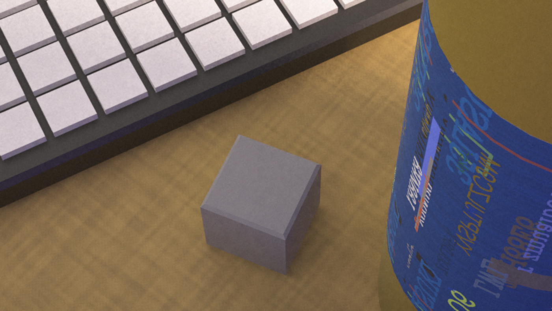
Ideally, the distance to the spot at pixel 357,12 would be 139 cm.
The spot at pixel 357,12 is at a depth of 38 cm.
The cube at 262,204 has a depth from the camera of 33 cm.
